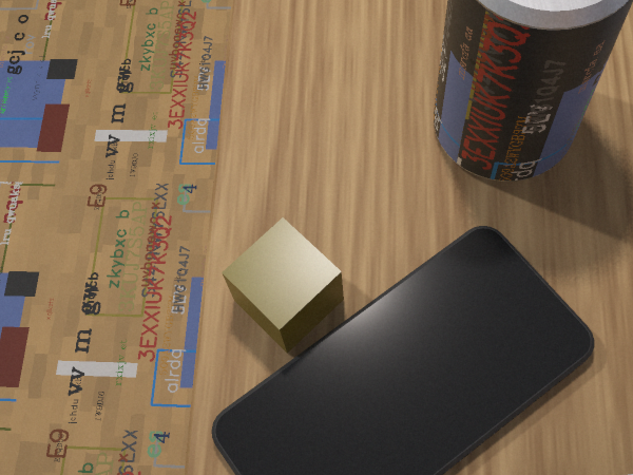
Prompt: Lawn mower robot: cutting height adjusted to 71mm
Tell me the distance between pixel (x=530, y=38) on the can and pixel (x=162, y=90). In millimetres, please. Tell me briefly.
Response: It's about 944mm.

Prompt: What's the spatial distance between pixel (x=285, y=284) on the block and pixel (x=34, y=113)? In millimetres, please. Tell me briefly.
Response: Approximately 936mm.

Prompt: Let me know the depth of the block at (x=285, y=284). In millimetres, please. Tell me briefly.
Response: Roughly 351mm.

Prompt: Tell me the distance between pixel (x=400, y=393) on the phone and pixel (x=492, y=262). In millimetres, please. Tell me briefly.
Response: It's about 71mm.

